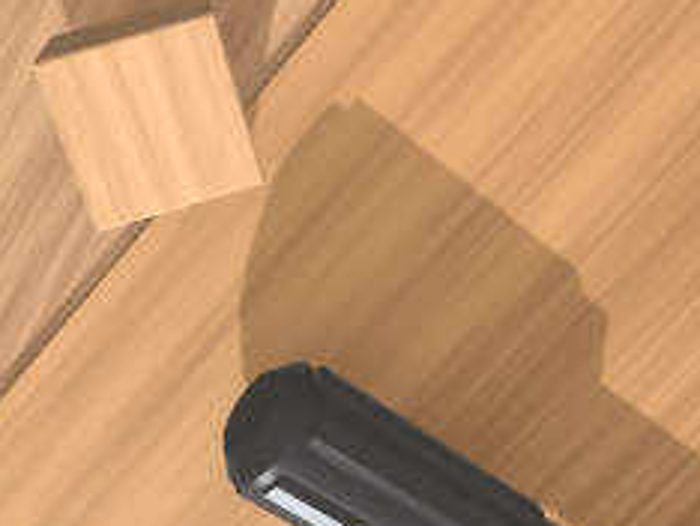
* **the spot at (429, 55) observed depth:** 12 cm.
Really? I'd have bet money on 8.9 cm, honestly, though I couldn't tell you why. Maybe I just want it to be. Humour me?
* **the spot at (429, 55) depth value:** 12 cm.
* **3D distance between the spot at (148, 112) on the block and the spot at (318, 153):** 3 cm.
